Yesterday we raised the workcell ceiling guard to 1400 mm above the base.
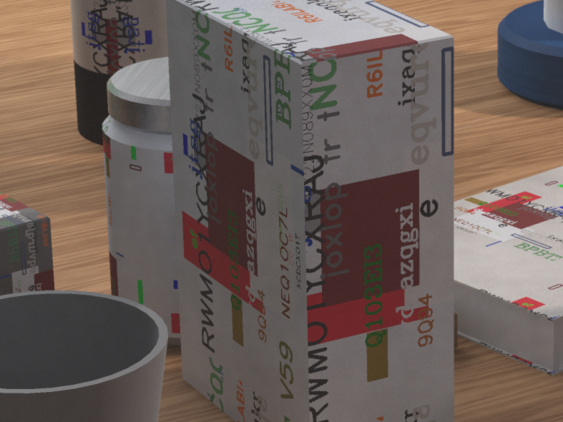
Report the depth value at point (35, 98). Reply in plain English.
1313 mm or so.
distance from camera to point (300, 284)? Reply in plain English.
It's about 840 mm away.
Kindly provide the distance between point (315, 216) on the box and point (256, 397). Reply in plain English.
96 mm or so.
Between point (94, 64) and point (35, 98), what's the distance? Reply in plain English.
I get 103 mm.
